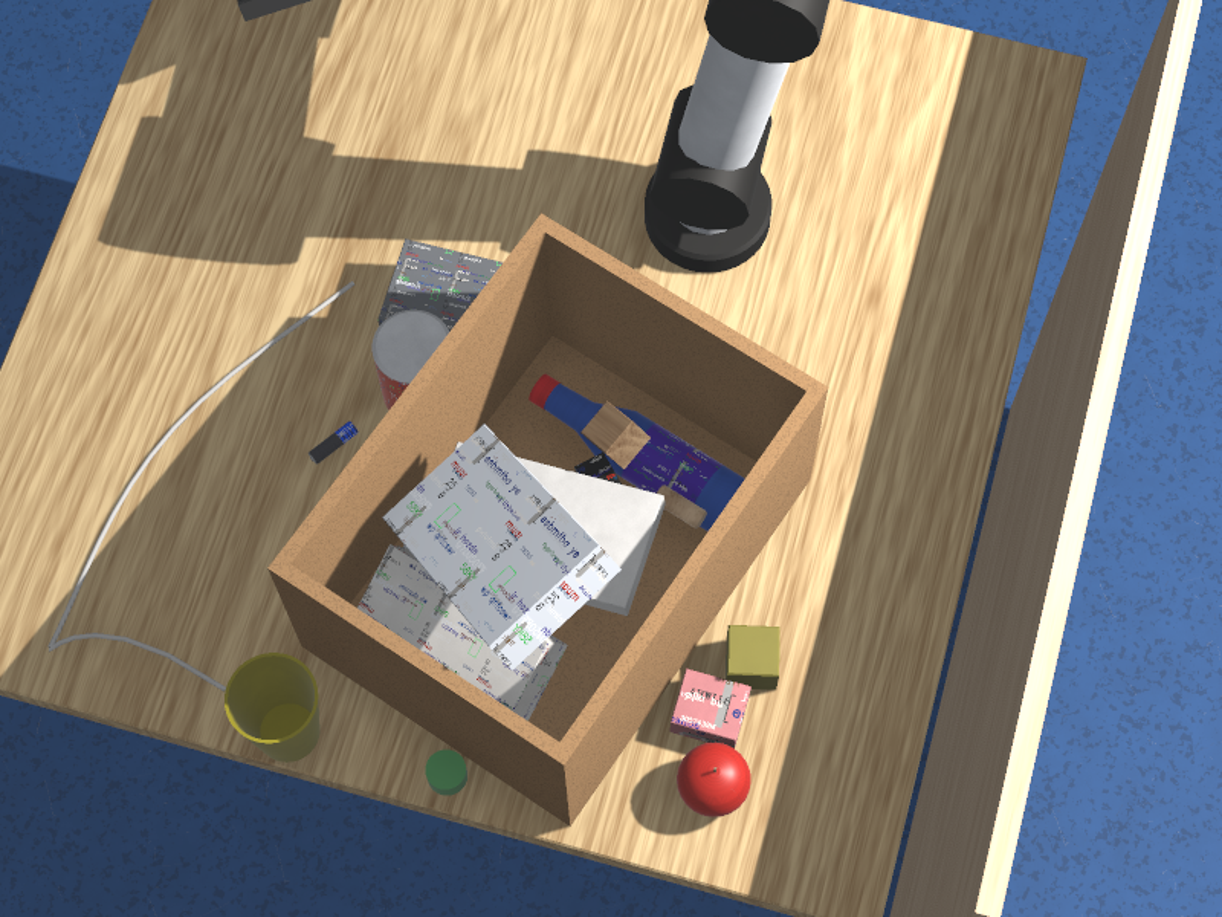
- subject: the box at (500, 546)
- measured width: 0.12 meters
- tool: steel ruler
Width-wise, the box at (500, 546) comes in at 0.12 meters.
